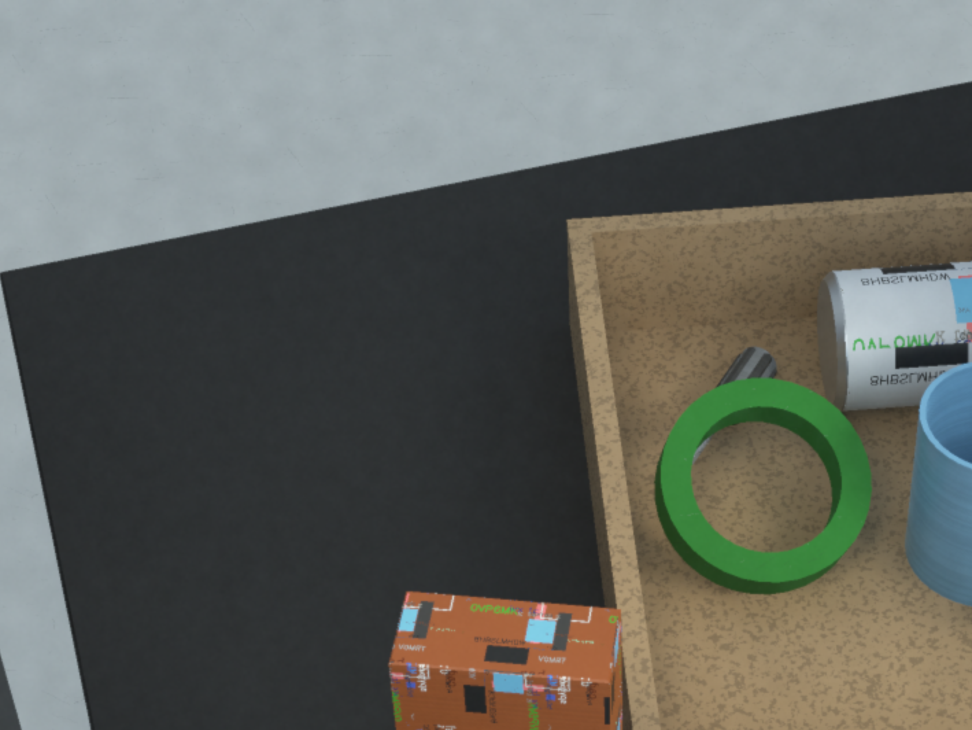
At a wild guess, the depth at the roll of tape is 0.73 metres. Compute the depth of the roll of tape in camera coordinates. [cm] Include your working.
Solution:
Real size: about 10.5 cm
Edge pixels: (668, 439), (857, 534)
Apparent size = sqrt((857 - 668)^2 + (534 - 439)^2) = 212 px
Focal length: about 2480 px
Depth = focal length * real size / apparent size = 2480 * 10.5 / 212 = 122.8 cm
